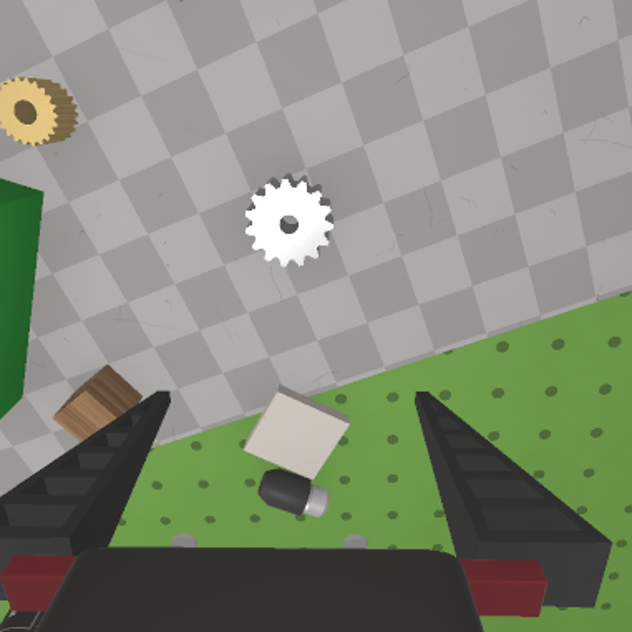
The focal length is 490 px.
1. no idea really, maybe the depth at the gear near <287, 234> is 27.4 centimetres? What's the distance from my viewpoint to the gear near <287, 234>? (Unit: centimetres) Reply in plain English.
It's roughly 22.1 centimetres from the lens.
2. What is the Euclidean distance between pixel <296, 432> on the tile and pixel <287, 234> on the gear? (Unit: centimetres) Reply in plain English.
Roughly 11.8 centimetres in a straight line.
